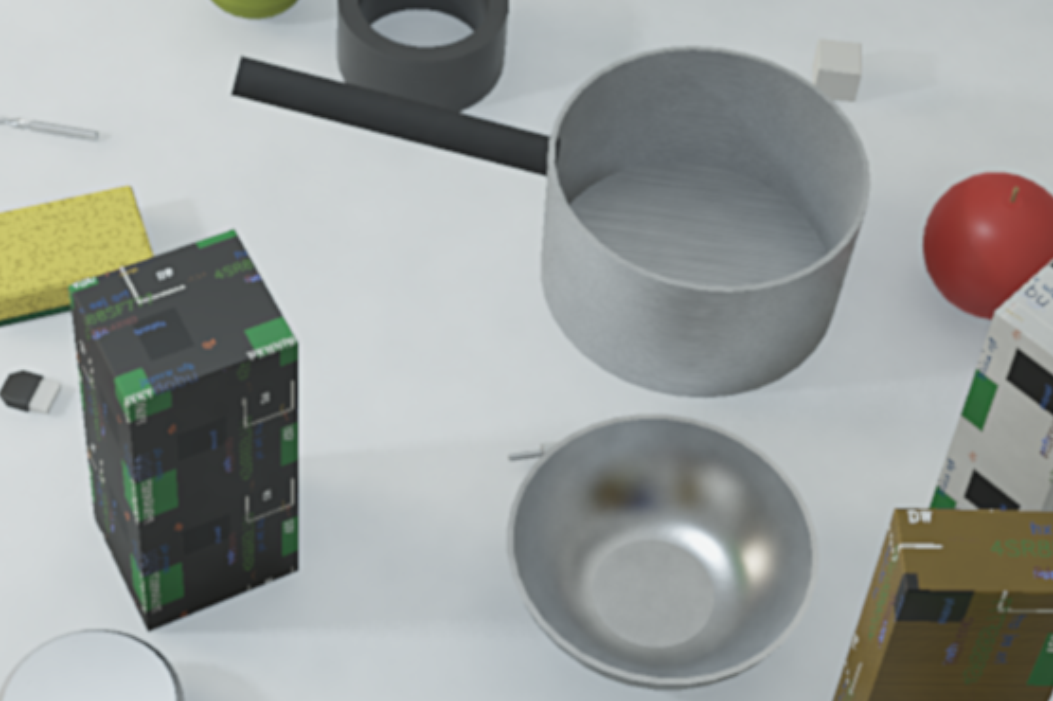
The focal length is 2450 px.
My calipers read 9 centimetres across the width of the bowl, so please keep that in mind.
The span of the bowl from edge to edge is 9 centimetres.
